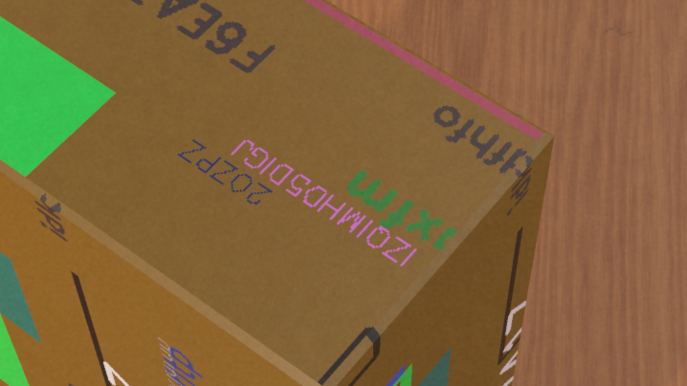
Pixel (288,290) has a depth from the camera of 15.2 centimetres.
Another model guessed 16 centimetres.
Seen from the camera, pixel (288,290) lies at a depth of 15.2 centimetres.
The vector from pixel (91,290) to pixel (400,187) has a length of 3.6 centimetres.
